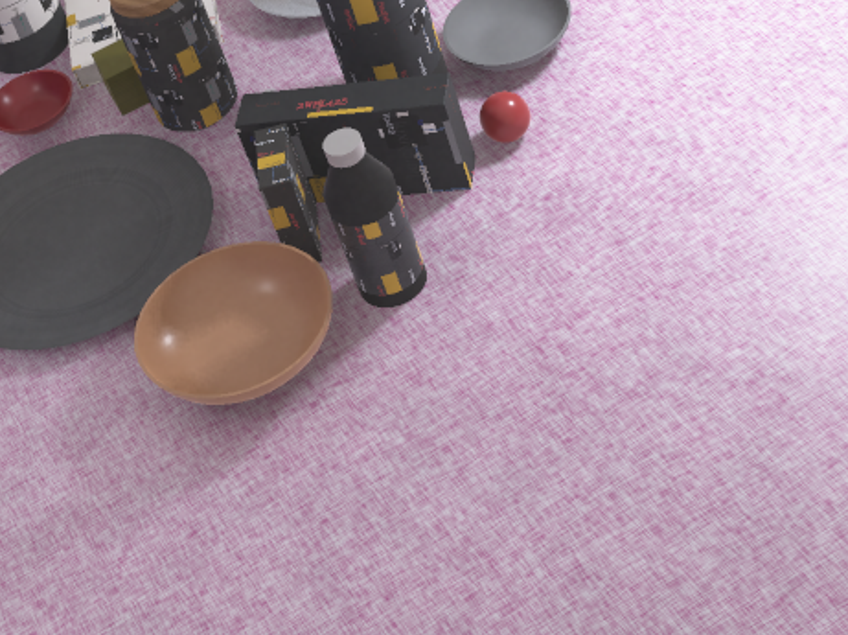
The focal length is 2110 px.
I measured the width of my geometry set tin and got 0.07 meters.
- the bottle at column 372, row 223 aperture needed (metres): 0.05
